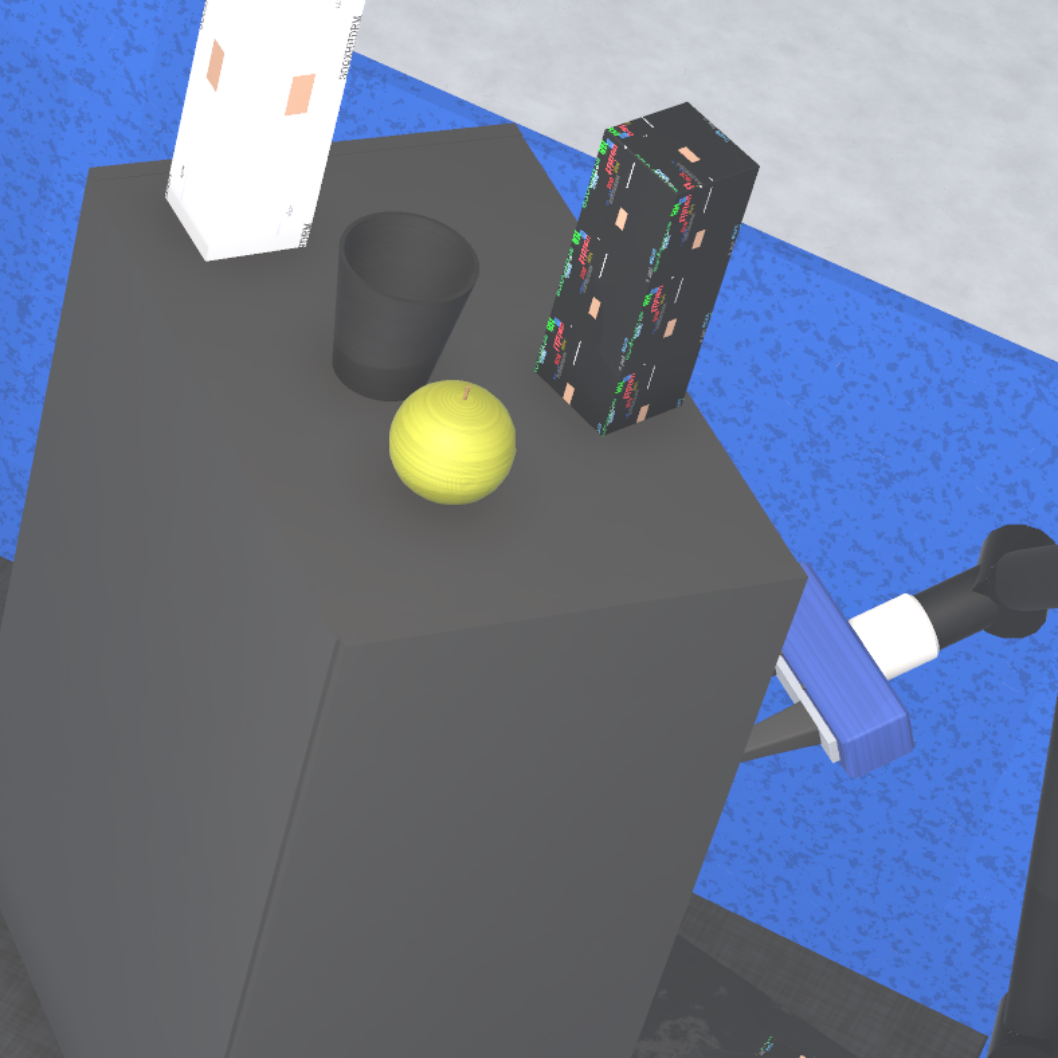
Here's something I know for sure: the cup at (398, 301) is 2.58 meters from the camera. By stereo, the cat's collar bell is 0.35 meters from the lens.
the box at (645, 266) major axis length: 0.21 meters.
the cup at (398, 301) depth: 2.58 meters.
